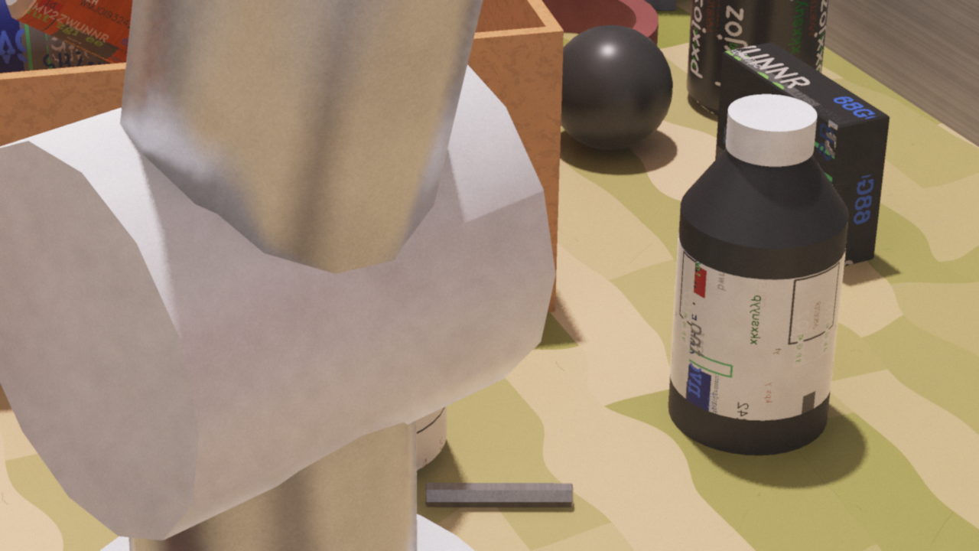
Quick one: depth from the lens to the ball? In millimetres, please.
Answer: 924
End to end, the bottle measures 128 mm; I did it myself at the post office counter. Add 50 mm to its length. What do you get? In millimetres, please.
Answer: 178
